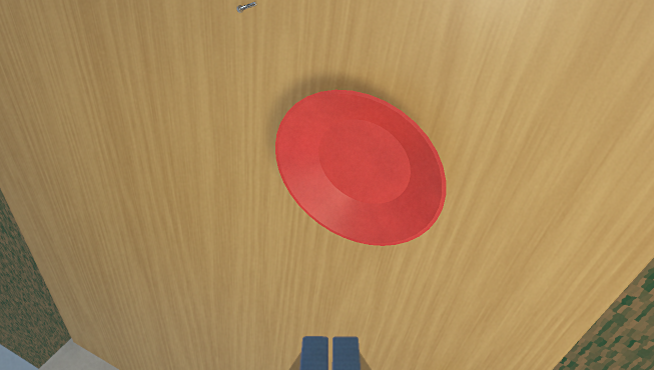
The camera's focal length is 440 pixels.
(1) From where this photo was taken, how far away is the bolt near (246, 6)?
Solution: Approximately 326 mm
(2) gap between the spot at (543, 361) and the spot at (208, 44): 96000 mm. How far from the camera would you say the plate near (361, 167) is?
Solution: Approximately 365 mm
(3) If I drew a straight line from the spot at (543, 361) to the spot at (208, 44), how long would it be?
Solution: It looks closer to 407 mm, so I'd double-check that 96000 mm.
